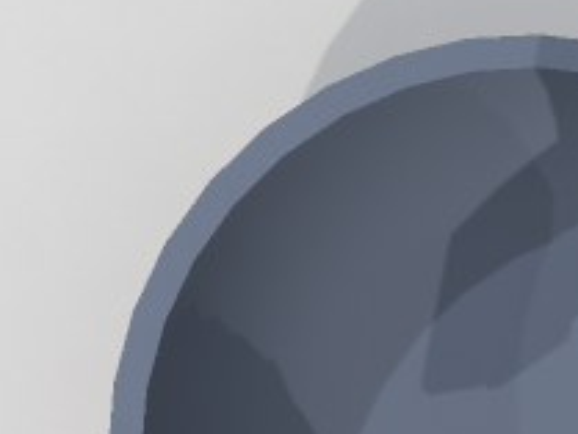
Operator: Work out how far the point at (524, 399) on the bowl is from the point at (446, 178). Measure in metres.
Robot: roughly 0.026 meters
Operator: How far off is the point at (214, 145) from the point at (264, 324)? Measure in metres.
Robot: roughly 0.02 meters
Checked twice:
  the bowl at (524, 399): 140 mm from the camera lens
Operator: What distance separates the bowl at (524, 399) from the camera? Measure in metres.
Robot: 0.14 meters
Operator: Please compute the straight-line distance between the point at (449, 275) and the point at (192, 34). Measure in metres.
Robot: roughly 0.037 meters
